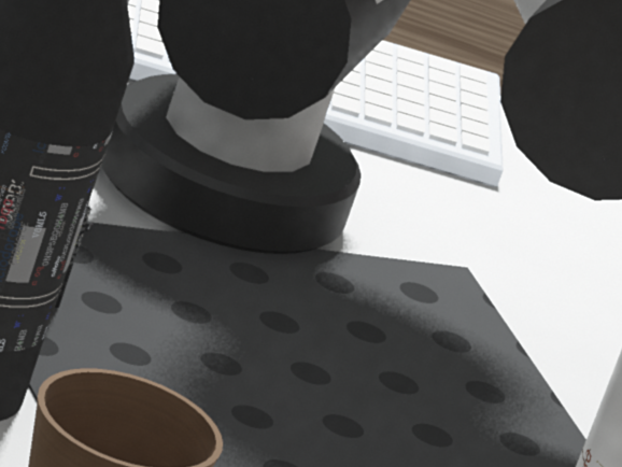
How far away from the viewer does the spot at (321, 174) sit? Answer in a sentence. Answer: The camera is 8.3 ft from the spot at (321, 174).
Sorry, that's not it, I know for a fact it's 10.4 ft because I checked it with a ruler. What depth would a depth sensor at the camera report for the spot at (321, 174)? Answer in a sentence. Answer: The camera is 10.4 ft from the spot at (321, 174).
